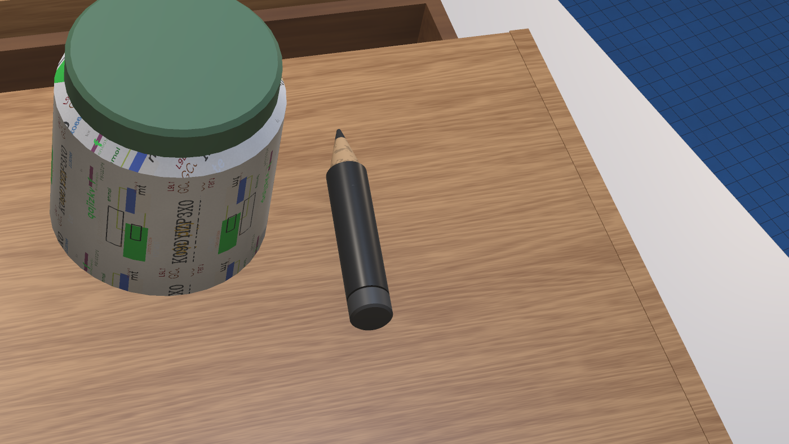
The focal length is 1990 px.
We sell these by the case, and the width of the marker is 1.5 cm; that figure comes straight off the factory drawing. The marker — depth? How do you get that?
True size ≈ 1.5 cm, as given
Edge pixels: (335, 232), (376, 226)
Size in pixels = √((376 − 335)² + (232 − 226)²) = 41 px
Depth = focal length × true size ÷ size in pixels = 1990 × 1.5 ÷ 41 = 72.8 cm
